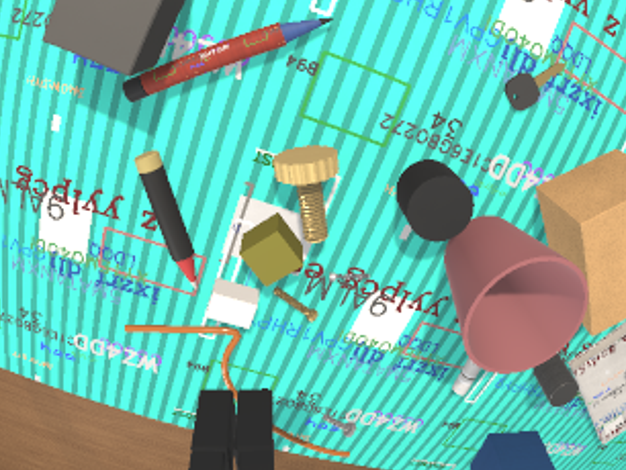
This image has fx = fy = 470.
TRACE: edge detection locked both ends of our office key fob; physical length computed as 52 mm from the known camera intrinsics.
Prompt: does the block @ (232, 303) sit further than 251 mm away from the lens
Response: Yes

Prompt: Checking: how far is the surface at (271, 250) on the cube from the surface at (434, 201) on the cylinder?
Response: Straight line: 105 mm.

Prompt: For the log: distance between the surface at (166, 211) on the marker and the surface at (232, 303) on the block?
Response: It comes to 78 mm.

